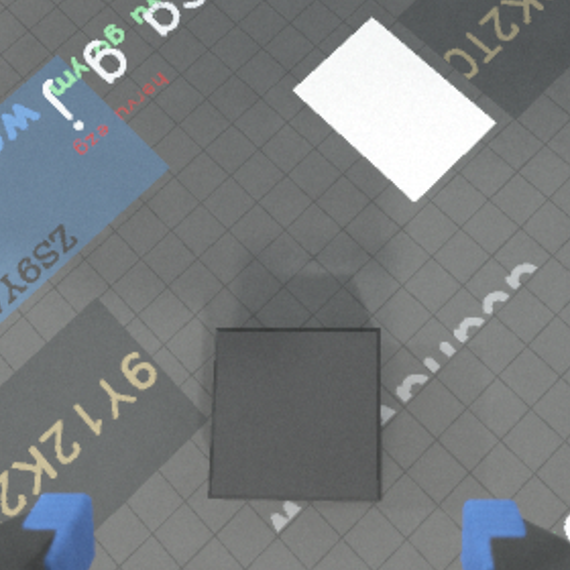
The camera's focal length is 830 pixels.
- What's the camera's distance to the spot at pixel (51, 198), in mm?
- 290 mm
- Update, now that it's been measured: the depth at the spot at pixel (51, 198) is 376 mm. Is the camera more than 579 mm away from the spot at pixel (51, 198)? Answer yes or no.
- no
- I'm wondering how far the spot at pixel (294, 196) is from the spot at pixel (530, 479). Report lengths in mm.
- 152 mm
